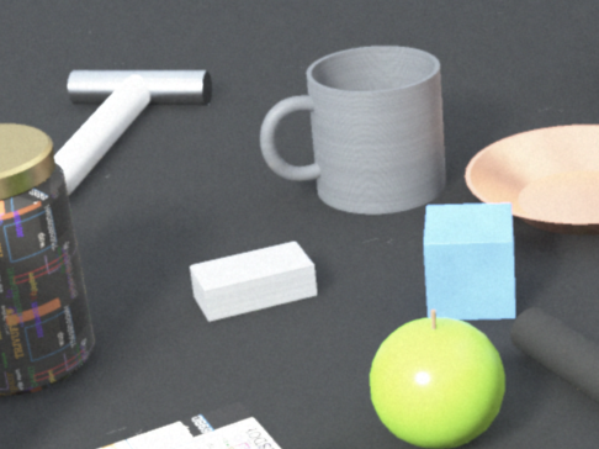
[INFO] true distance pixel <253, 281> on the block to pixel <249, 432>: 23.7 cm
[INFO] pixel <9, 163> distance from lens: 76.3 cm
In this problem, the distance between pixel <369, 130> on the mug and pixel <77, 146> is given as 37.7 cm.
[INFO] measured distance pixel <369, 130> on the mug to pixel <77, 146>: 37.7 cm
